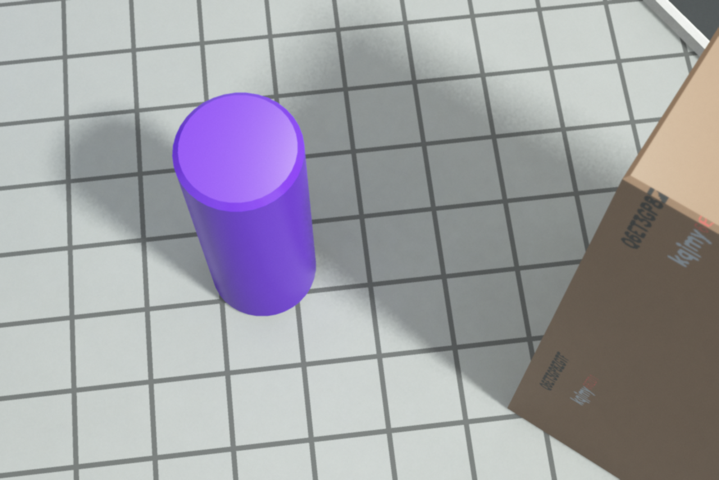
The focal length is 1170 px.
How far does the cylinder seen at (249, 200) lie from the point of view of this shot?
Along the camera's viewing axis, the cylinder seen at (249, 200) is 0.255m out.
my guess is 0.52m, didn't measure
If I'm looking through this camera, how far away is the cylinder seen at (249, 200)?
The distance between the lens and the cylinder seen at (249, 200) is 0.255m.
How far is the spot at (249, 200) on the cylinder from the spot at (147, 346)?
The 3D distance between the spot at (249, 200) on the cylinder and the spot at (147, 346) comes to 0.086m.
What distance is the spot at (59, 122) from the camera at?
The camera is separated from the spot at (59, 122) by 0.349m.
